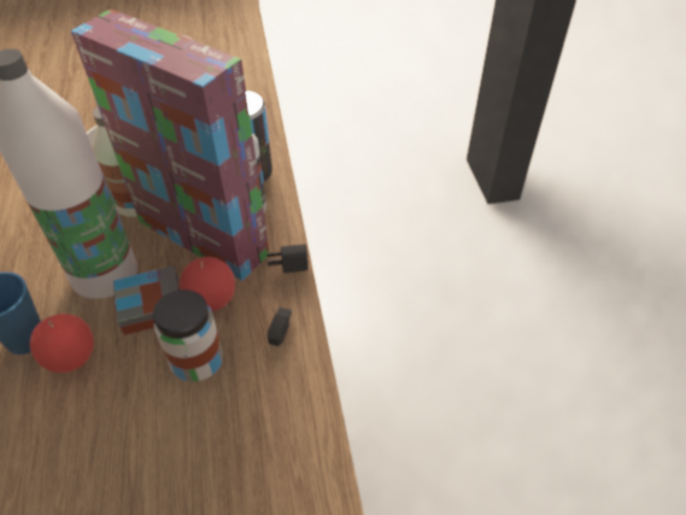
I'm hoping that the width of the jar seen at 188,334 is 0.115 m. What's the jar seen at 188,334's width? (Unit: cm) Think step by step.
Depth: about 66.6 cm
Endpoints: (161, 344), (214, 326)
Size in the image = sqrt((214 - 161)^2 + (344 - 326)^2) = 56 px
Focal length: about 630 px
Real size = depth * size in the image / focal length = 66.6 * 56 / 630 = 5.9 cm
